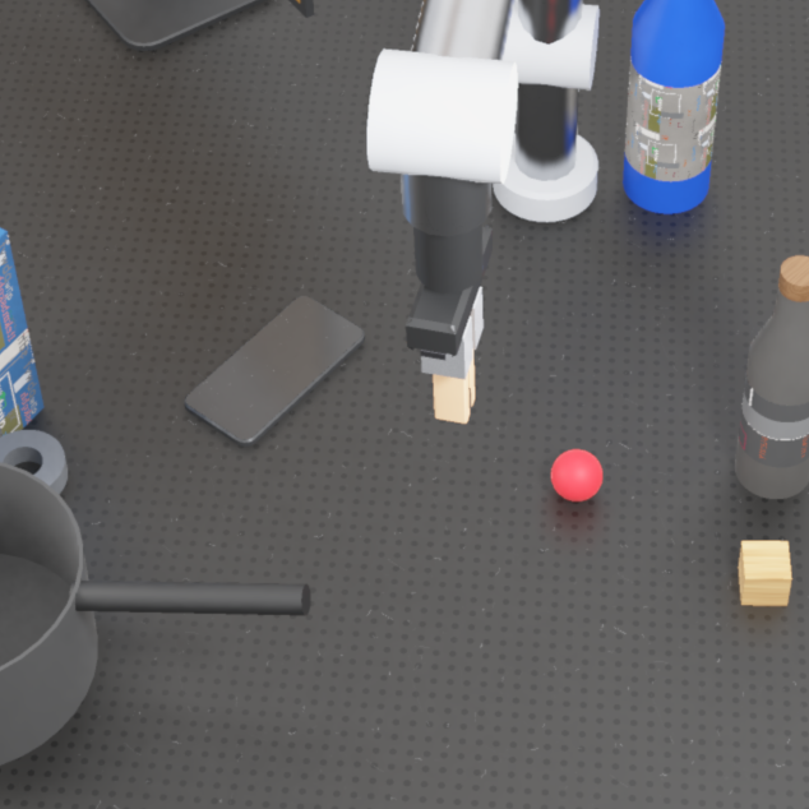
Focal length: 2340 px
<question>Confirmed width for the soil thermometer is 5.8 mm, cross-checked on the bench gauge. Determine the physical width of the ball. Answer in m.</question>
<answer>around 0.04 metres</answer>
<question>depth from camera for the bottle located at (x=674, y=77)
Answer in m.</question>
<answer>around 1.93 metres</answer>
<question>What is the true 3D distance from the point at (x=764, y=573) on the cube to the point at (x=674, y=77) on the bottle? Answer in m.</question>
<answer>around 0.43 metres</answer>
